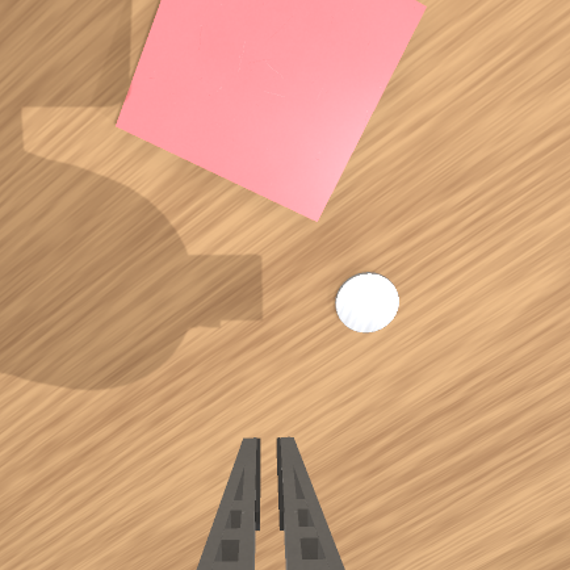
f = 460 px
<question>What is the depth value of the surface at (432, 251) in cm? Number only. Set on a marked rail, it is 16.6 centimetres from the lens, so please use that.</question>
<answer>16.6</answer>
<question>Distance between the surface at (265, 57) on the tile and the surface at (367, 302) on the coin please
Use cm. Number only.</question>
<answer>9</answer>
